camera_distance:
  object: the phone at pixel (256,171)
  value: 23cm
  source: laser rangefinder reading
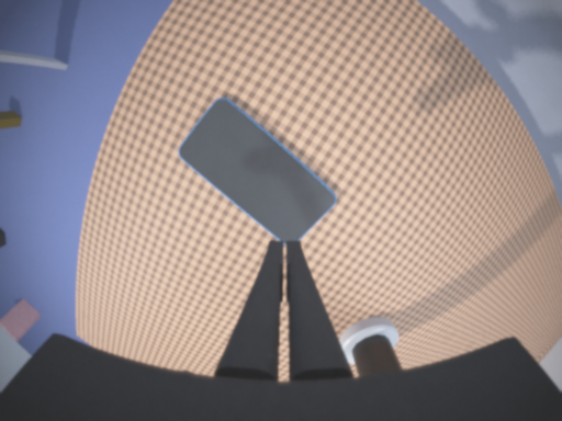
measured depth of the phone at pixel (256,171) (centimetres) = 23
